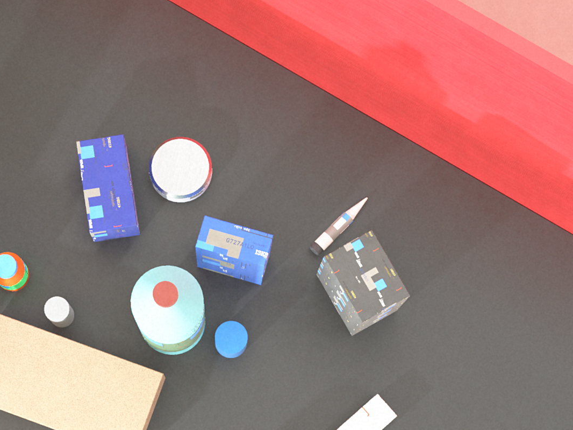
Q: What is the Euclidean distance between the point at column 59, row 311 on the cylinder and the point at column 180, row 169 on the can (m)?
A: 0.25
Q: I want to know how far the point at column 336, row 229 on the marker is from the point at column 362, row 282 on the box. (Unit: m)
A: 0.18
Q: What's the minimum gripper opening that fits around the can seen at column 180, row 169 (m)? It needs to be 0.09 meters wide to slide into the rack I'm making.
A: 0.08
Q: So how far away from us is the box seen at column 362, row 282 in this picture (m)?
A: 2.16
